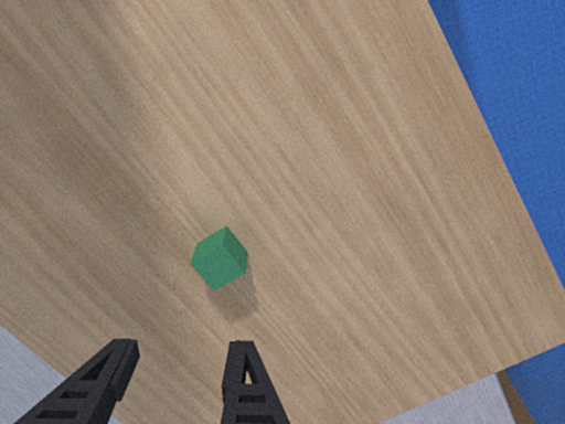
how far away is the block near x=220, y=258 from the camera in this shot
31 cm

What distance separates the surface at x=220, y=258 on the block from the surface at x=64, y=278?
13.9 cm

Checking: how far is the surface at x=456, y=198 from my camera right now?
32.2 cm

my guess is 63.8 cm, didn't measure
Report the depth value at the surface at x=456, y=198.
32.2 cm

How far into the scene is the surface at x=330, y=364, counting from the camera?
39.5 cm

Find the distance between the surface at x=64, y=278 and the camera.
35.1 cm

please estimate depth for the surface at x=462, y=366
39.7 cm

